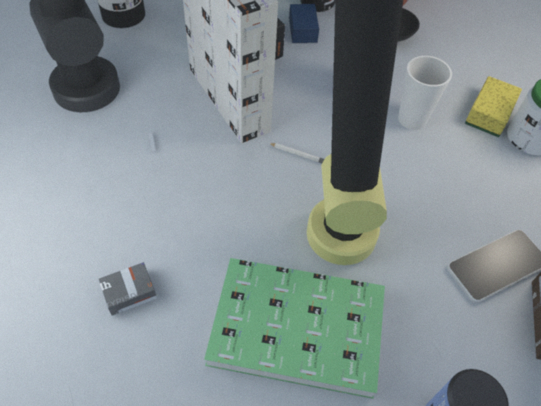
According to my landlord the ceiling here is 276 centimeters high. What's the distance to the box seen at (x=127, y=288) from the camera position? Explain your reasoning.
Actual size ≈ 6.4 cm
Endpoints: (104, 297), (150, 280)
Apparent size = √((150 - 104)² + (297 - 280)²) = 49 px
Focal length ≈ 560 px
Depth = focal length · actual size / apparent size = 560 · 6.4 / 49 = 73.1 cm
